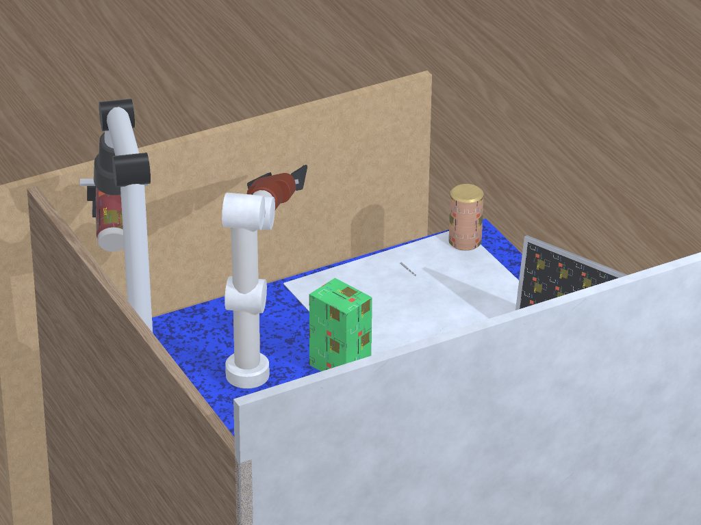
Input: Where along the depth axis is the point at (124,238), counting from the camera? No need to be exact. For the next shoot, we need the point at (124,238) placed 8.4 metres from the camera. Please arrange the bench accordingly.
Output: roughly 4.6 metres
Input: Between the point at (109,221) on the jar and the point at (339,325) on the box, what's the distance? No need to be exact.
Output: roughly 0.5 metres
